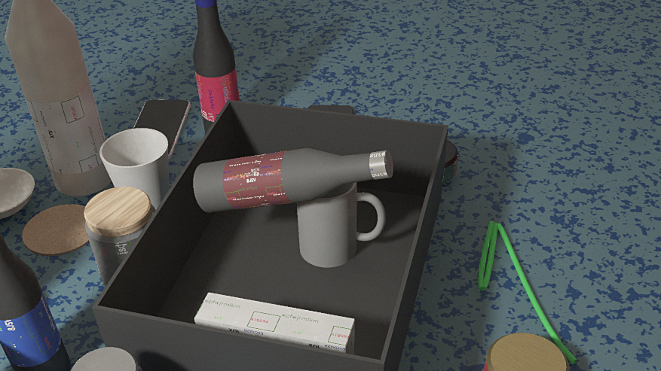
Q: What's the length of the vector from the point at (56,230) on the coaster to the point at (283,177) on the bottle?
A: approx. 371 millimeters
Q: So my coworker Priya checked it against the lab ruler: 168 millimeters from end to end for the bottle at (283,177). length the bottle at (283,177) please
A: 168 millimeters
